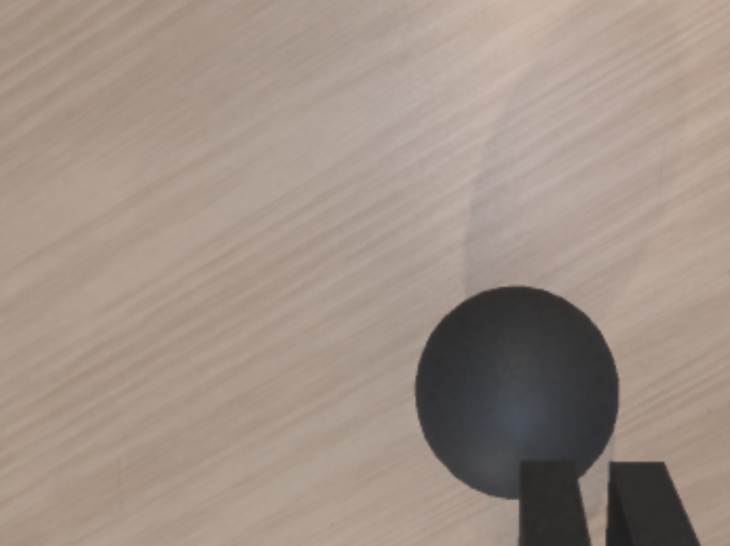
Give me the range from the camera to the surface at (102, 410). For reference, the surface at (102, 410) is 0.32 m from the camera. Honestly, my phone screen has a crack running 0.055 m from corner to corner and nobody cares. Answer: 0.32 m
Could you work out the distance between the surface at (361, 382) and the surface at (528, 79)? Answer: 0.15 m
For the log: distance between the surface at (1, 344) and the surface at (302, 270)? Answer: 0.141 m
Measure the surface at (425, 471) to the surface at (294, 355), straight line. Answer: 0.079 m
